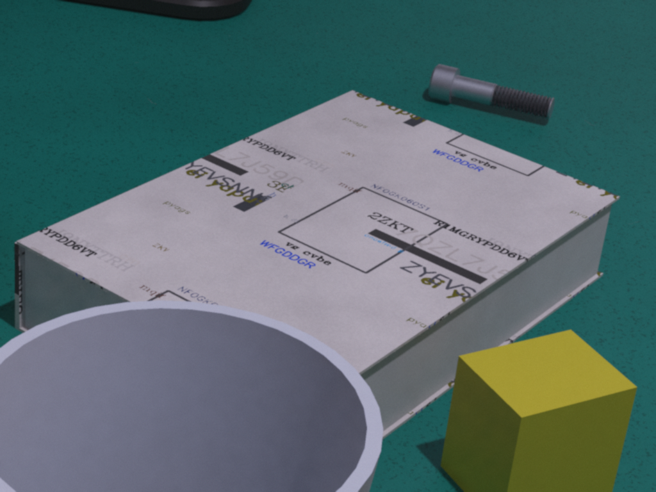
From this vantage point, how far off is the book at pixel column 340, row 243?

47.9 cm

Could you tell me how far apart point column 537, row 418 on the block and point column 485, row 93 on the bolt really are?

27.7 cm

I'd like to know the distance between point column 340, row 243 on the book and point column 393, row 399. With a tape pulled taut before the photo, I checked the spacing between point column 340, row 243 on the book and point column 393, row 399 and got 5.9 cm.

5.9 cm

